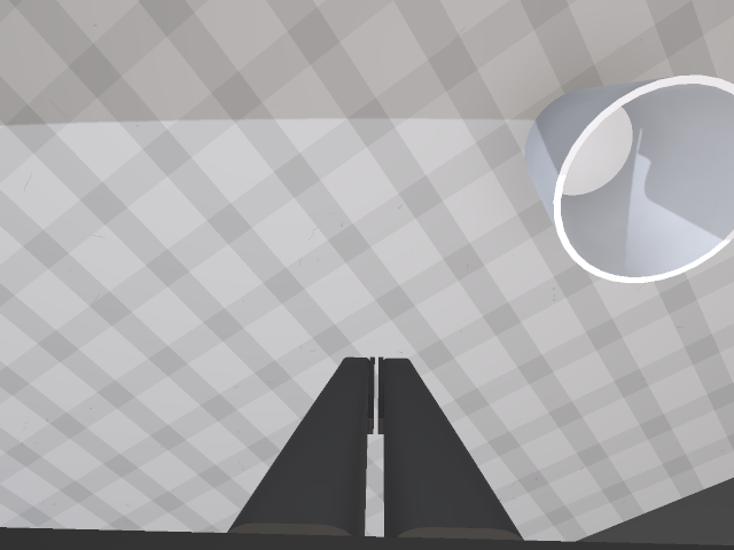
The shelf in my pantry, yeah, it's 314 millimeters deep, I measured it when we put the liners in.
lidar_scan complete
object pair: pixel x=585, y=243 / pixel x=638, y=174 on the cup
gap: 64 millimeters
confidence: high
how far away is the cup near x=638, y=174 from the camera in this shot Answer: 264 millimeters
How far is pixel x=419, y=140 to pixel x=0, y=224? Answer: 254 millimeters
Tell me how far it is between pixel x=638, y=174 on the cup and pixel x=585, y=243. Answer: 64 millimeters
